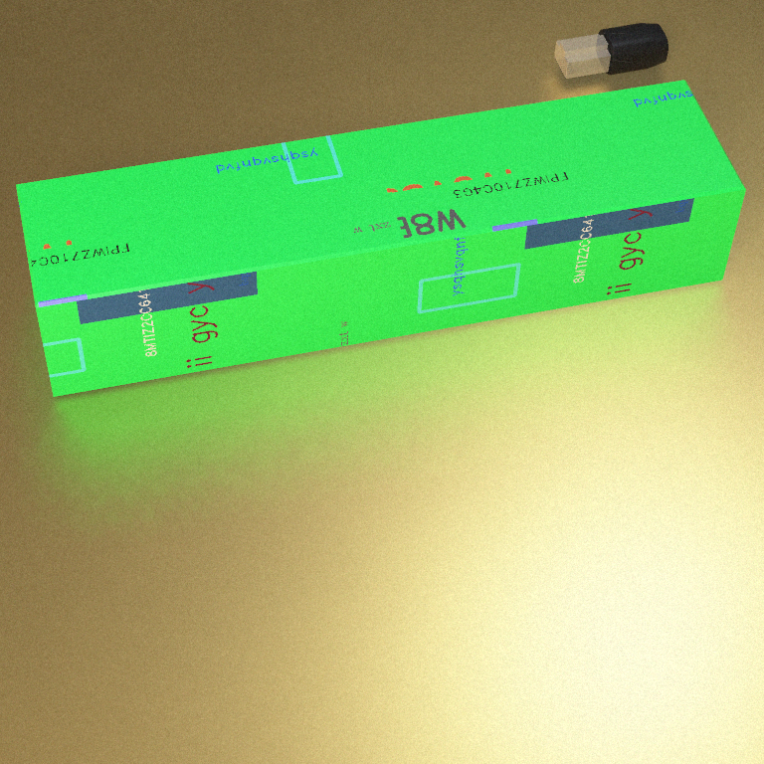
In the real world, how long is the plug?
The longest visible dimension of the plug is 0.036 m.
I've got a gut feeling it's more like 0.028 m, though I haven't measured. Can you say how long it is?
The true length of the plug, not its pixel size, is 0.036 m.
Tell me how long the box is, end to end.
The longest visible dimension of the box is 0.197 m.
